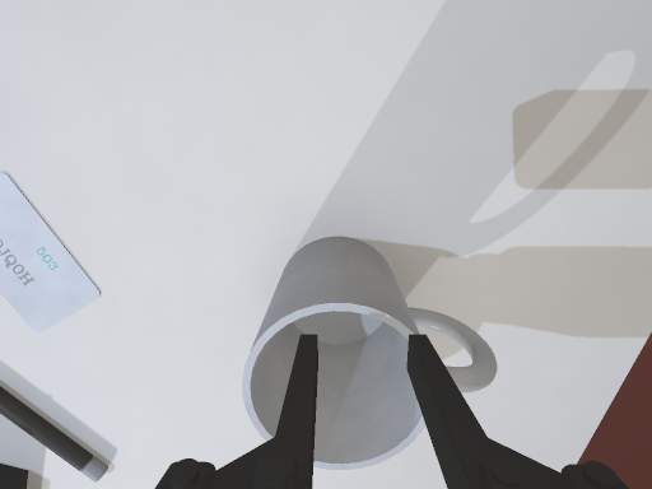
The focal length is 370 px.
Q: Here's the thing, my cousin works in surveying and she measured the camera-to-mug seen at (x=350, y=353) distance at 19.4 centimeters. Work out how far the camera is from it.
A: 19.4 centimeters
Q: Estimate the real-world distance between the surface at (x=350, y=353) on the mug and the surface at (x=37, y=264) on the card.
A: 17.4 centimeters
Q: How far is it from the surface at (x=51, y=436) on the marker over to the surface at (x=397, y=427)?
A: 21.4 centimeters
